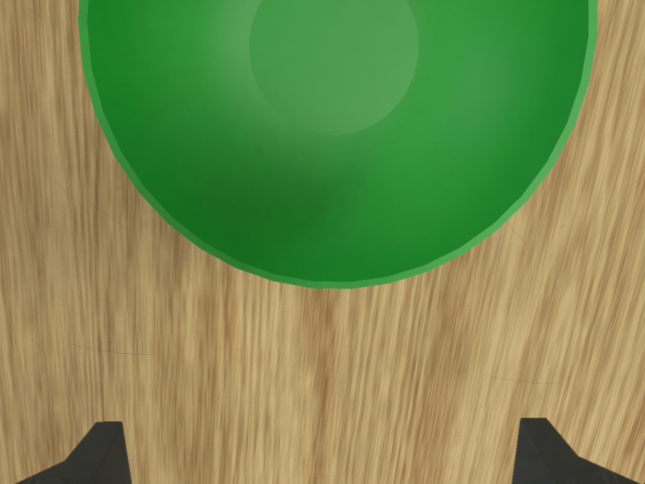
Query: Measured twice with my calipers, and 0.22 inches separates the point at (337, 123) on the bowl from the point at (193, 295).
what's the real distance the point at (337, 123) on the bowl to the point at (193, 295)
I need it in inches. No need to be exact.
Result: I think there's been a mix-up: it looks like 4 inches, not 0.22 inches.
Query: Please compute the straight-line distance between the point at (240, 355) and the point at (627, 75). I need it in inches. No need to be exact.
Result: 9 inches
